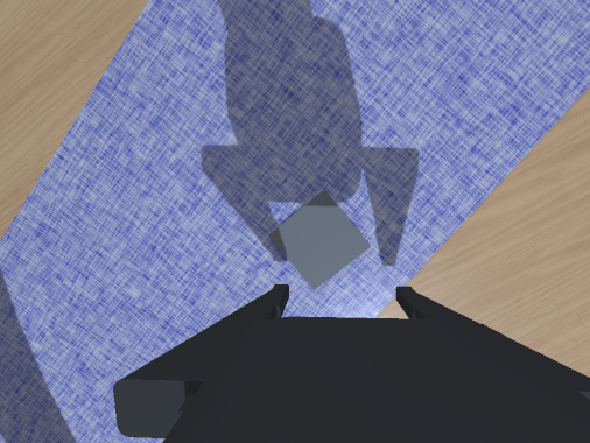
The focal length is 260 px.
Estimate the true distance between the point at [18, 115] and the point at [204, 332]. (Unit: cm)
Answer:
Looks like 21.4 centimetres.
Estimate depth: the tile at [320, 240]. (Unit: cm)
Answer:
Close to 16.9 centimetres.
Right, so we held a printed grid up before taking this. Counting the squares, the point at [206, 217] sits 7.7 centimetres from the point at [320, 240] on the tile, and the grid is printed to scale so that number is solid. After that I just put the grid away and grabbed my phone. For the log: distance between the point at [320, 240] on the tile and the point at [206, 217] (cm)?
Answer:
7.7 centimetres, as you mentioned.
